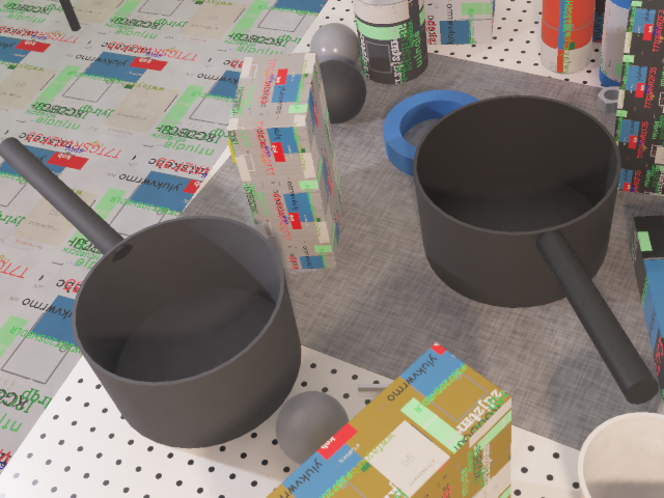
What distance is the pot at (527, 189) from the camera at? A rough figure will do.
86 cm

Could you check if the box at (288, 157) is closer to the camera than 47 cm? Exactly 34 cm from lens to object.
yes

